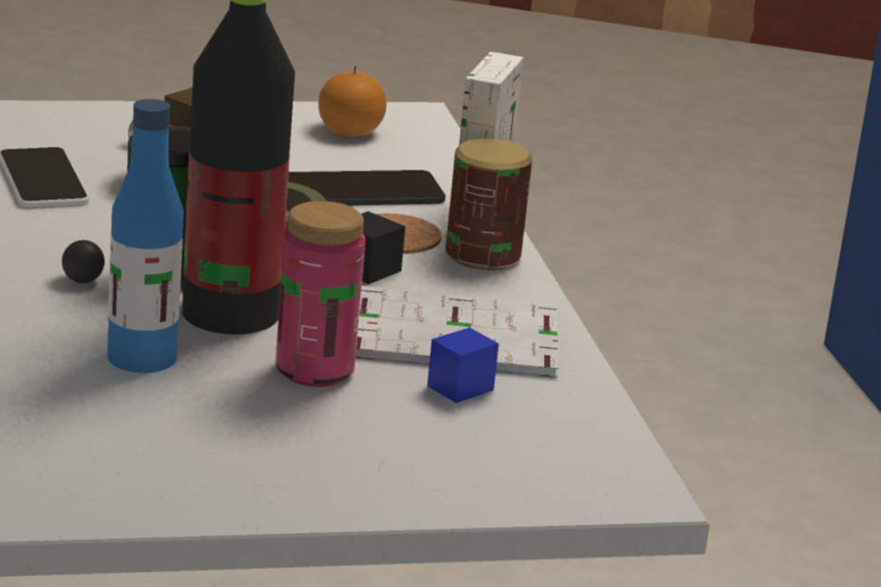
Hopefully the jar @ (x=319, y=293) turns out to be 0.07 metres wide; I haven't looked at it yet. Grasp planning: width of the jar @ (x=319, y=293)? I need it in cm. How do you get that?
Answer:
Distance ≈ 186.1 cm
Edge pixels: (280, 291), (360, 296)
Span in the image = √((360 - 280)² + (296 - 291)²) = 80 px
Focal length ≈ 2230 px
True span = distance × span in the image / focal length = 186.1 × 80 / 2230 = 6.7 cm
